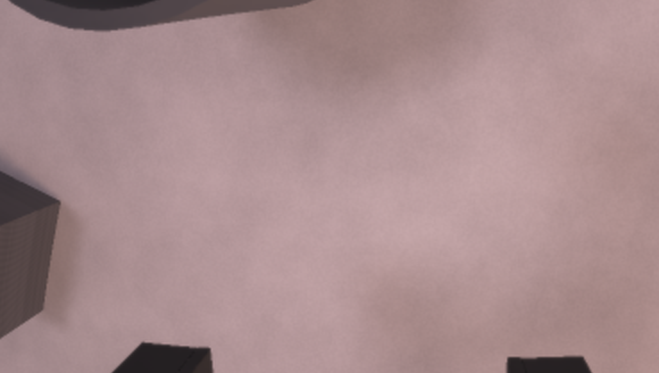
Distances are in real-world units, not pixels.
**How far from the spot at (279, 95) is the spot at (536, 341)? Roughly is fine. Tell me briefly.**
Looks like 4 inches.

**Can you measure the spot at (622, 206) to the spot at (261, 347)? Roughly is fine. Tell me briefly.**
Looks like 5 inches.

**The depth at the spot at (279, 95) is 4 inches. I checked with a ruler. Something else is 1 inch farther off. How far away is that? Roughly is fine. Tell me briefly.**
Going by the figure you gave, it's 5 inches.

